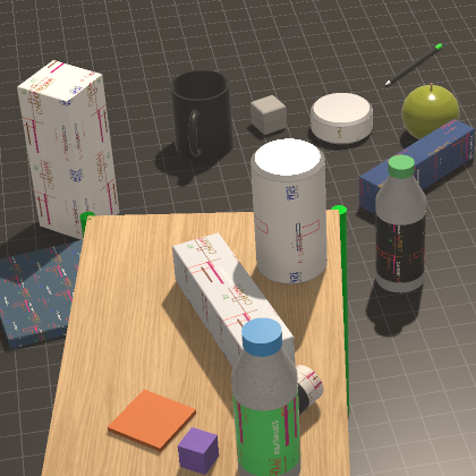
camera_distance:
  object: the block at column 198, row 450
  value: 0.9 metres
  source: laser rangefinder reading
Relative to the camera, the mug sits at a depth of 1.5 metres.
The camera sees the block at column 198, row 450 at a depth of 0.9 metres.
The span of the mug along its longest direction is 0.1 metres.
